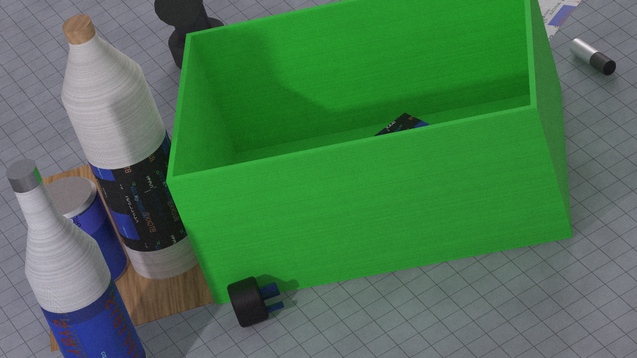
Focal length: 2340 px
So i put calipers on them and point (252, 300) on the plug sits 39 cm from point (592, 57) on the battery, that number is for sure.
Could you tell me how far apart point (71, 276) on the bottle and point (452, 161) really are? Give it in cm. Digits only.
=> 31
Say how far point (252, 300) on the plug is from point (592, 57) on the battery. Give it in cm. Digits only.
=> 39
